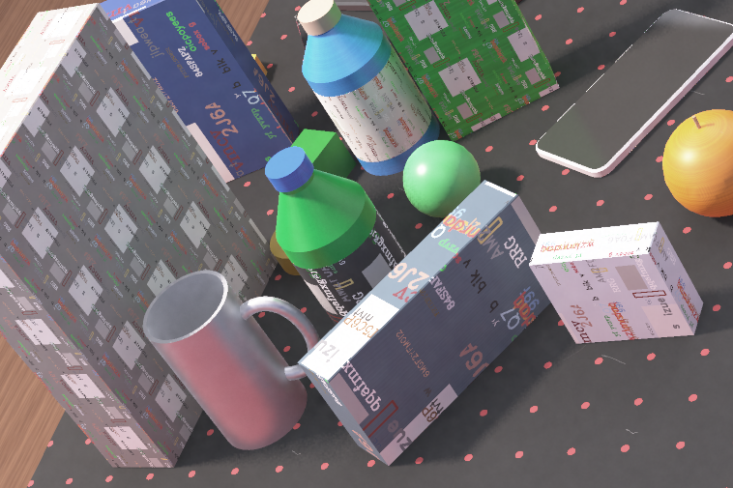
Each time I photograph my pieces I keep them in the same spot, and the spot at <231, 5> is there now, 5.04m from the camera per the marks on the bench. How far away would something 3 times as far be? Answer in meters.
15.12m.
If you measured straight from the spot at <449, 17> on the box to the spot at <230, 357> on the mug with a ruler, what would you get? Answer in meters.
0.44m.
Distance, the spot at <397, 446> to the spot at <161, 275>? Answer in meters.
0.31m.
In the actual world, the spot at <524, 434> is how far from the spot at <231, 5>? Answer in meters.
3.24m.
